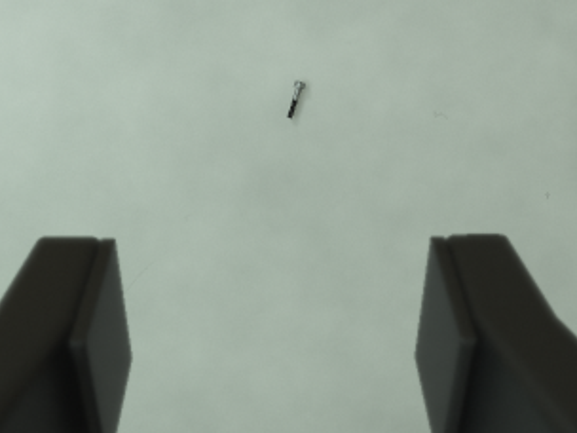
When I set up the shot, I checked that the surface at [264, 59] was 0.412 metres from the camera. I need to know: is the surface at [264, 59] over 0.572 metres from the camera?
no

